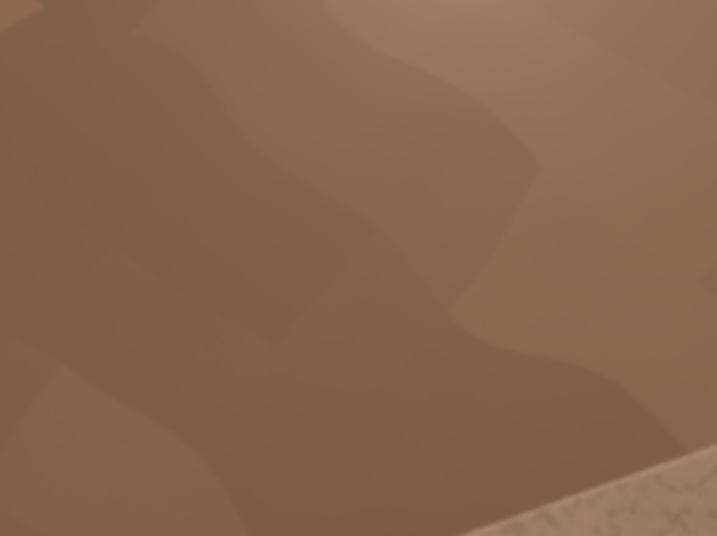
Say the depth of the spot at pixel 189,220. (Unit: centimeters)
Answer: 22.9 cm
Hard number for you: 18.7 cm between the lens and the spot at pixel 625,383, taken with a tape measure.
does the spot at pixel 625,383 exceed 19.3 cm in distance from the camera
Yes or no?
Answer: no
